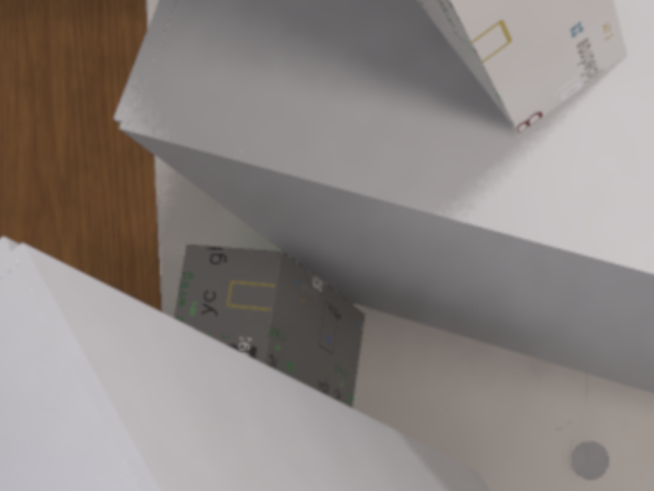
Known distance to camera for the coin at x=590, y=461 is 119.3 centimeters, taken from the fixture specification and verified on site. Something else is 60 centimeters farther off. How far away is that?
179.3 centimeters.
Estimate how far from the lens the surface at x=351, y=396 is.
Approximately 125.7 centimeters.
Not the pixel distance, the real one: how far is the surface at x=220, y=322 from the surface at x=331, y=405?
Approximately 27.7 centimeters.
